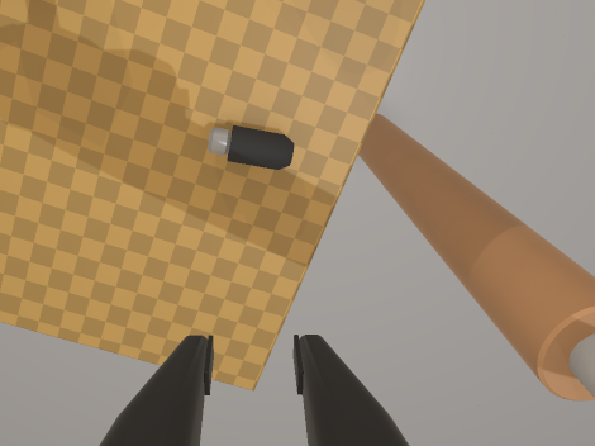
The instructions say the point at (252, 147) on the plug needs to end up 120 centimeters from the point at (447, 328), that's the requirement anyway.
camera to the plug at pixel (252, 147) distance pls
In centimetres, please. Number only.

34.2

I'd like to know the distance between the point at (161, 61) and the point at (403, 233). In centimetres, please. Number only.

96.1

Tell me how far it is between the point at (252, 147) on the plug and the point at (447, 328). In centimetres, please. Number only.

111.7

